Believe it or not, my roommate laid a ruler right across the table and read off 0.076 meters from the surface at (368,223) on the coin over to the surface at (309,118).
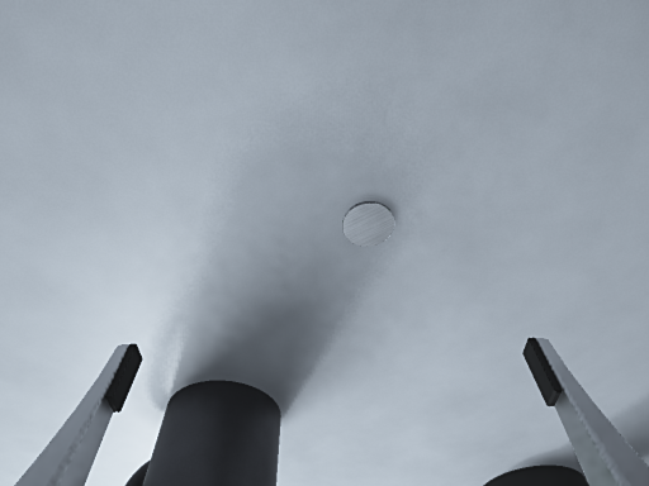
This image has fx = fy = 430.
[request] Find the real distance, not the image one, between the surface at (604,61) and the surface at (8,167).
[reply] Straight line: 0.329 meters.
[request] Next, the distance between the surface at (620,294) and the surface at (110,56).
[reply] It comes to 0.363 meters.
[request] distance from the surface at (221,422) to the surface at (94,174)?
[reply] It comes to 0.207 meters.
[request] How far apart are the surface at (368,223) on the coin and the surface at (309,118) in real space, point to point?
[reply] You said it's 0.076 meters.
